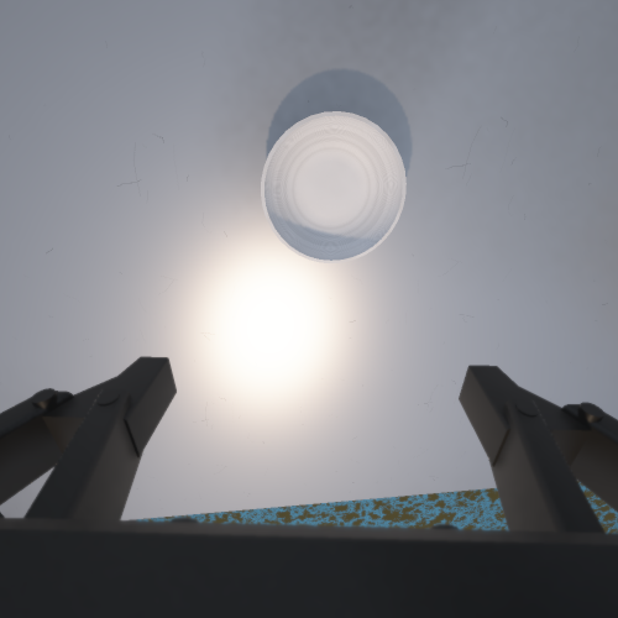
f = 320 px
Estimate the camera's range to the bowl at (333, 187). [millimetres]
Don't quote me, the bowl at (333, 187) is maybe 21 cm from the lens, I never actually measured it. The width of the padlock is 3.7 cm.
290 millimetres
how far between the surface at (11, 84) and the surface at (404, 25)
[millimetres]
310 millimetres
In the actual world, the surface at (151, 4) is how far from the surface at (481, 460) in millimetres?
659 millimetres
